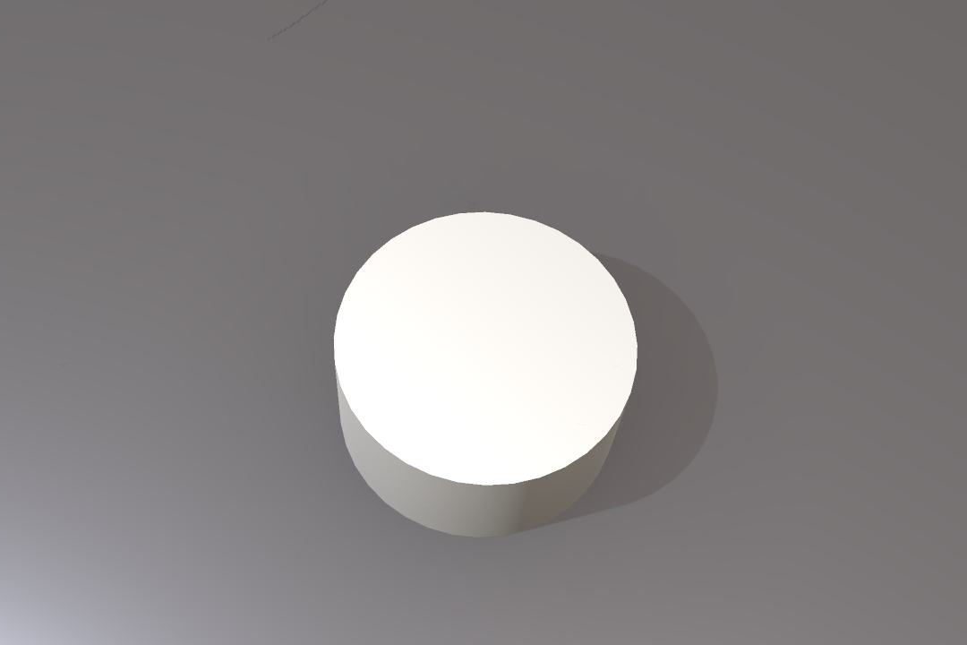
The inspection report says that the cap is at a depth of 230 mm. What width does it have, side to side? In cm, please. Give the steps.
Distance from the camera = 23.0 cm (your figure)
Endpoints: (336, 374), (634, 374)
Size in pixels = 634 - 336 = 298 px
Focal length ≈ 1370 px
True size = distance from the camera · size in pixels / focal length = 23.0 · 298 / 1370 = 5.0 cm
